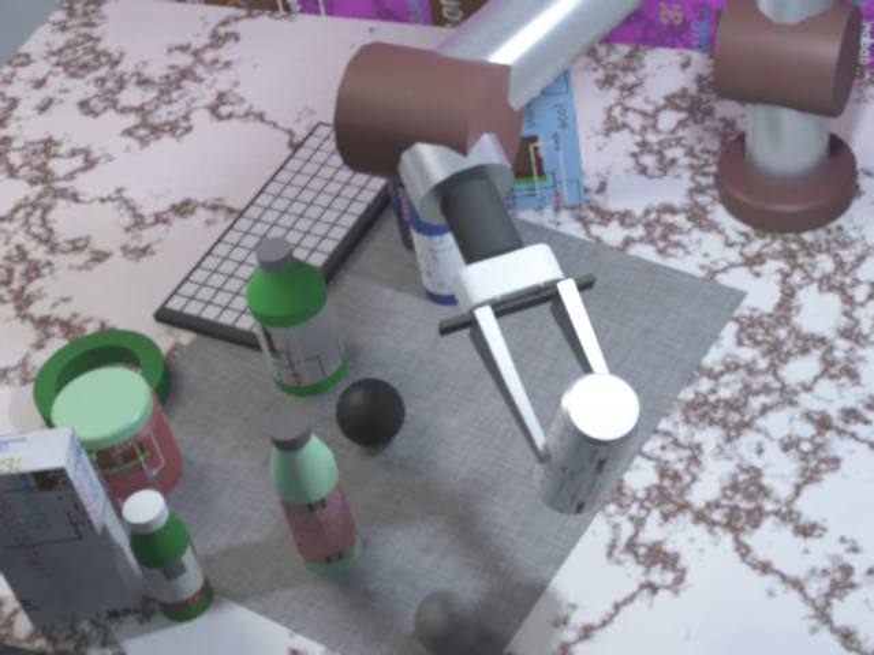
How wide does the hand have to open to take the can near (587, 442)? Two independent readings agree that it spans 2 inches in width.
2 inches
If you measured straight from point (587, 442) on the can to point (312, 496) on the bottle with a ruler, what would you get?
about 10 inches
